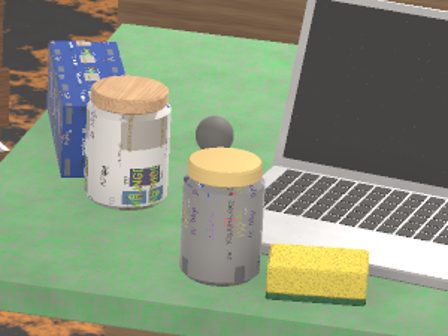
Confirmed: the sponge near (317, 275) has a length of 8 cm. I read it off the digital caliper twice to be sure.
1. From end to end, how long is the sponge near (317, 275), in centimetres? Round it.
8 cm.
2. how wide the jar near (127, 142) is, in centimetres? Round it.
7 cm.
